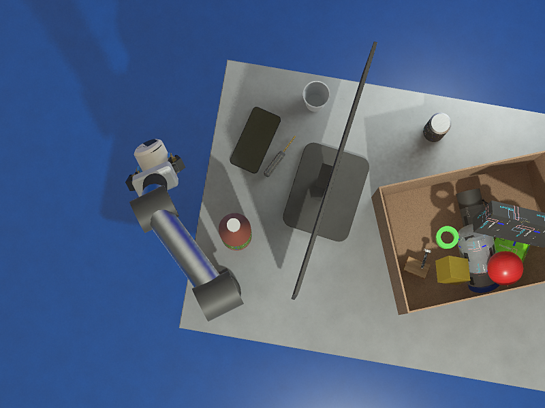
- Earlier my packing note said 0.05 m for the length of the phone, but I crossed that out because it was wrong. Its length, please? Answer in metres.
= 0.16
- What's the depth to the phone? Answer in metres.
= 3.23
